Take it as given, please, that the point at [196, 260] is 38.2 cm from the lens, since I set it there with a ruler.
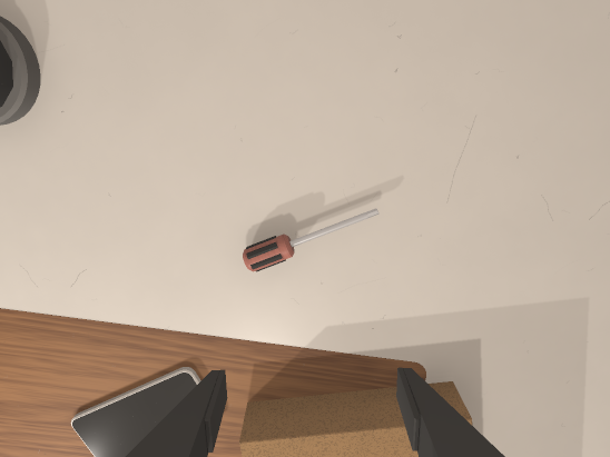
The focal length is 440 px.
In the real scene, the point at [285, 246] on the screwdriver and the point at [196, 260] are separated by 8.4 cm, point to point.
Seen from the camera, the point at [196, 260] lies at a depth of 38.2 cm.
